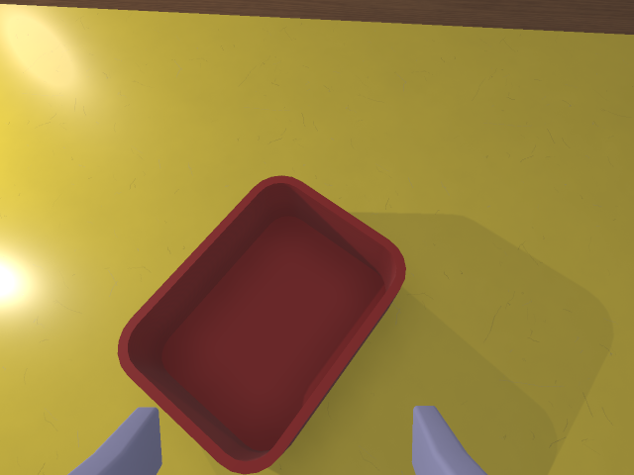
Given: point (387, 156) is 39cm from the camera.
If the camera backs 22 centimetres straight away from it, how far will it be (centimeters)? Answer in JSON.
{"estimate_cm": 61}
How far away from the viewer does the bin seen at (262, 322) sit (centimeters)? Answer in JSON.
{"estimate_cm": 33}
